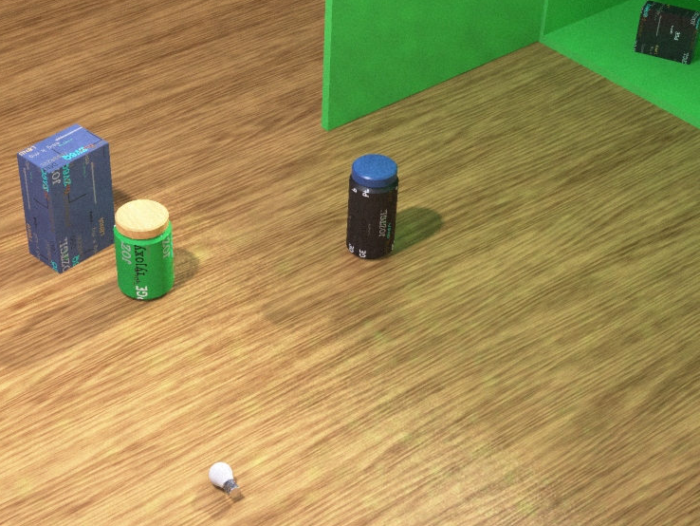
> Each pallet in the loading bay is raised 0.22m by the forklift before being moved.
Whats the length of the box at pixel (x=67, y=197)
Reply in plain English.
The overall length of the box at pixel (x=67, y=197) works out to 0.17m.
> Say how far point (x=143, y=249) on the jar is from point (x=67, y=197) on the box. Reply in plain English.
The distance from point (x=143, y=249) on the jar to point (x=67, y=197) on the box is 0.12m.
